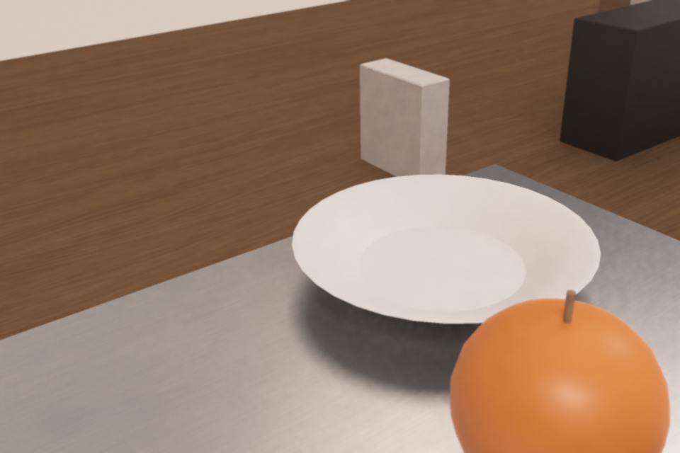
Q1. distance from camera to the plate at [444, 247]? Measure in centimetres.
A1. 37.3 cm

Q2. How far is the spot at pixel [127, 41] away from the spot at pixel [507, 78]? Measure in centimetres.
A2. 229.5 cm

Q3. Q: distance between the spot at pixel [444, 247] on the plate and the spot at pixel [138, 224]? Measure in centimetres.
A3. 215.4 cm

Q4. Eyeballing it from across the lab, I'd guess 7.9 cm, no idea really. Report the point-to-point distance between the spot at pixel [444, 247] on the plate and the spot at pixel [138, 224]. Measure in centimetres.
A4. 215.4 cm

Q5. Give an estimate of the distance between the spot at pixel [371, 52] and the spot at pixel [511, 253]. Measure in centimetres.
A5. 393.8 cm

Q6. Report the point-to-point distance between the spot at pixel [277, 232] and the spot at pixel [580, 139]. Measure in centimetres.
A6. 126.9 cm

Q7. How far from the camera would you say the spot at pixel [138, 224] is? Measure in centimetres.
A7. 241.1 cm

